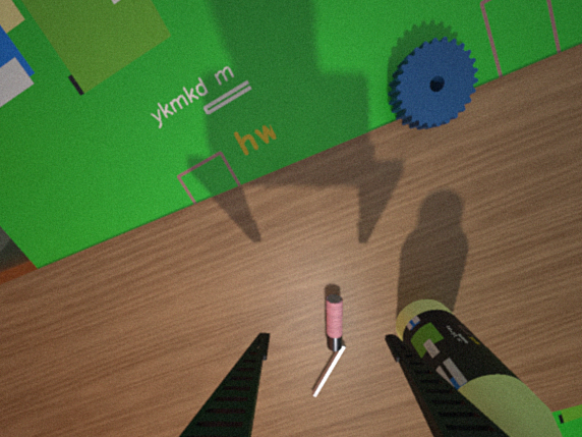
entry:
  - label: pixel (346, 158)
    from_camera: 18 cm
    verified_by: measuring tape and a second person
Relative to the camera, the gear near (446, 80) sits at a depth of 15.2 cm.
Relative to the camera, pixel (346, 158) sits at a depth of 18 cm.
